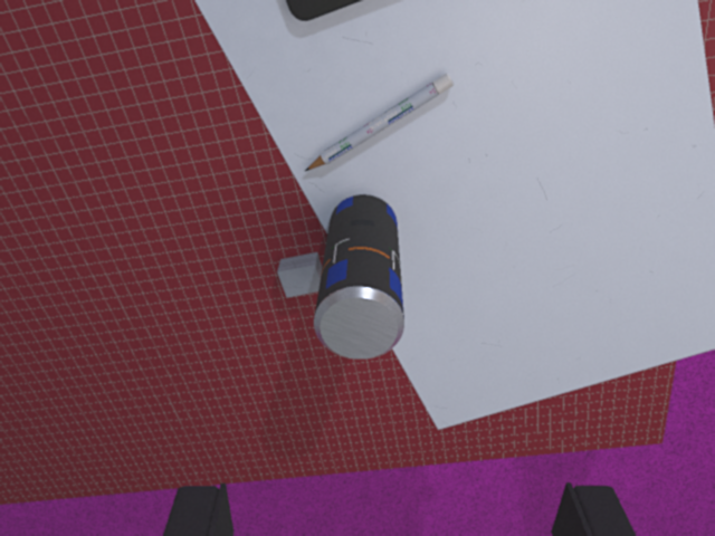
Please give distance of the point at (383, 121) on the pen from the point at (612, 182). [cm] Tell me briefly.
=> About 17.8cm apart.
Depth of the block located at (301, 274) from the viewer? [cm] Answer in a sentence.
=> The depth is 43.2cm.
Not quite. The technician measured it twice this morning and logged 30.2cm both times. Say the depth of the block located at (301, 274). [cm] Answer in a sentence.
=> The camera is 30.2cm from the block located at (301, 274).
